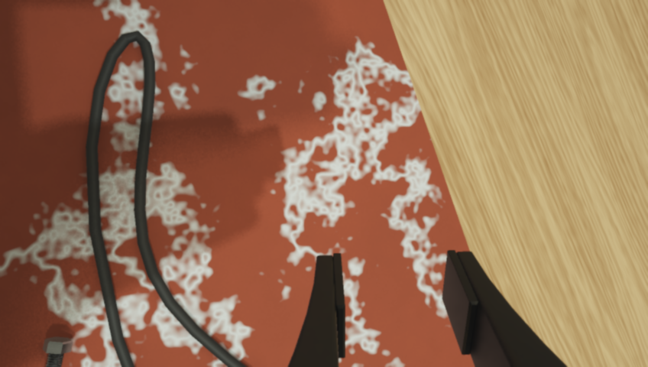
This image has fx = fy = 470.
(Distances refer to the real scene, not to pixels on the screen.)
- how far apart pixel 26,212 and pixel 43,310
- 1.6 inches
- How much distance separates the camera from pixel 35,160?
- 8 inches
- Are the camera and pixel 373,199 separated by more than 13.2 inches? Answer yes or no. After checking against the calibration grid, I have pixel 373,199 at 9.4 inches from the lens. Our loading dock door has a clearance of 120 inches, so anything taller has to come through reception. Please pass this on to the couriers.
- no
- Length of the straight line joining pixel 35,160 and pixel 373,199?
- 6 inches
